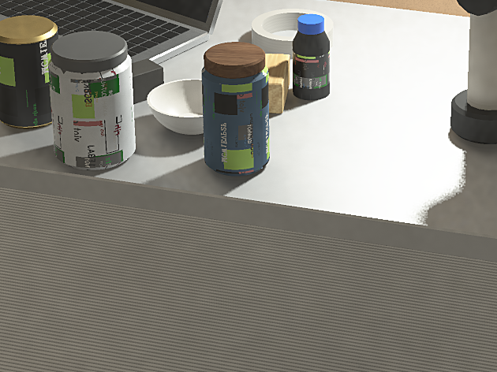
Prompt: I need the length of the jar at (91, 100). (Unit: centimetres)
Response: ~15 cm

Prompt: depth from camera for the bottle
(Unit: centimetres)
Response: ~198 cm

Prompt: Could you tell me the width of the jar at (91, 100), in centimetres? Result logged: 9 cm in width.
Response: 9 cm

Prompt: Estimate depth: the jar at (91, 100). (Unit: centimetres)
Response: ~190 cm

